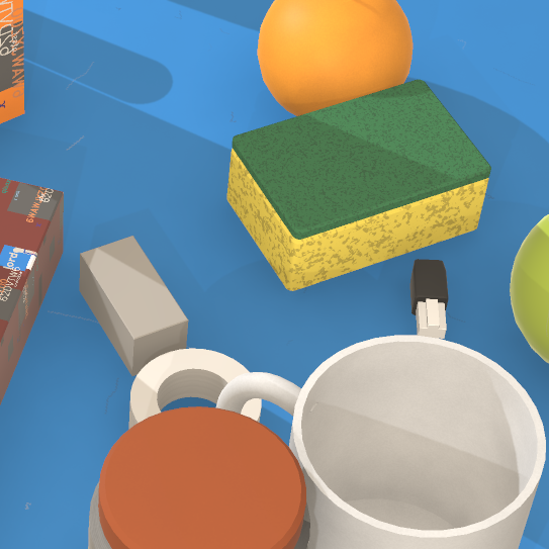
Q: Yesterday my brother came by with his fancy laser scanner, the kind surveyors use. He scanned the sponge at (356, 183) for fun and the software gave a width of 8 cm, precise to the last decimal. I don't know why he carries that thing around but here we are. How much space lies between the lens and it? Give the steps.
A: Physical span ≈ 8.0 cm (from the question)
Edges: (332, 105), (384, 260)
Span in pixels = √((384 − 332)² + (260 − 105)²) = 163 px
Focal length ≈ 2060 px
Distance from the camera = focal length × physical span / span in pixels = 2060 × 8.0 / 163 = 101.1 cm
